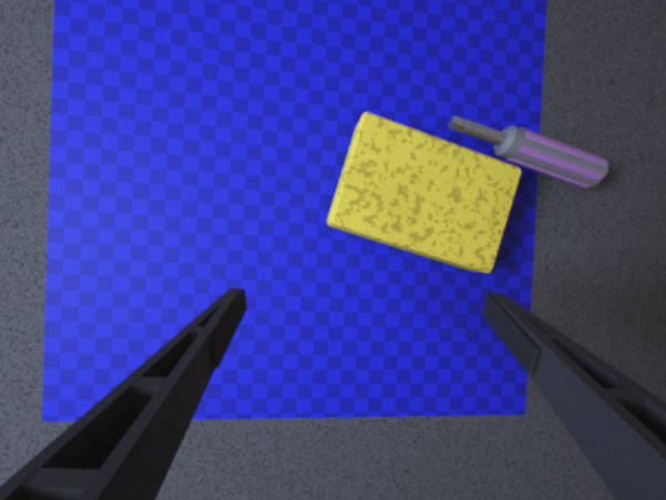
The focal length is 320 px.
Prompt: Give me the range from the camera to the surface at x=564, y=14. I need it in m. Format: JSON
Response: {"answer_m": 0.232}

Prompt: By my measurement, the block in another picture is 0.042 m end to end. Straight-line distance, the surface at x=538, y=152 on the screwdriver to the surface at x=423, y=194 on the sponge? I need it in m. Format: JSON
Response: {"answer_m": 0.086}

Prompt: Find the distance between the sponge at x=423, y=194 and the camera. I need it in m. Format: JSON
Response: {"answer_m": 0.189}

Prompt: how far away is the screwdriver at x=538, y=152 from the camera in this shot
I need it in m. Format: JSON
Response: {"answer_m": 0.208}

